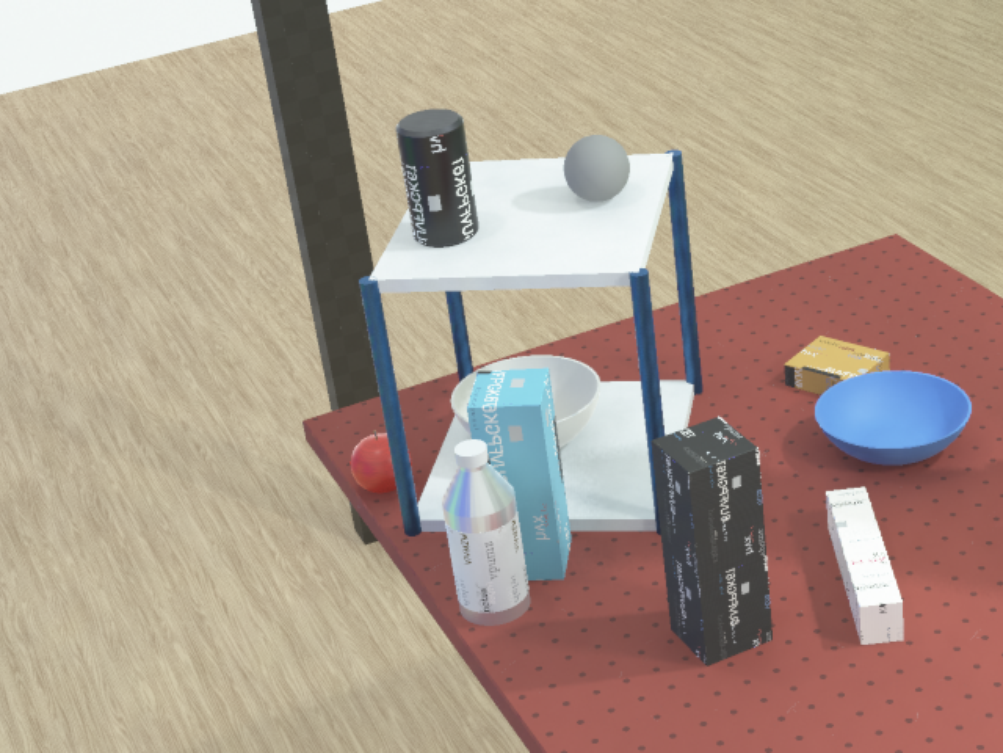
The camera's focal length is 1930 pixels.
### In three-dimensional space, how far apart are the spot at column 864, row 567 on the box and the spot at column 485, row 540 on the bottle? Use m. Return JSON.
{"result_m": 0.3}

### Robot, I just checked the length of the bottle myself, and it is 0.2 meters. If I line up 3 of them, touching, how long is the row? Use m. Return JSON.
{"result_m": 0.6}

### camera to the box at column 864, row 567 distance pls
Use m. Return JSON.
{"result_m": 1.9}

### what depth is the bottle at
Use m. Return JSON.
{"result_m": 1.9}

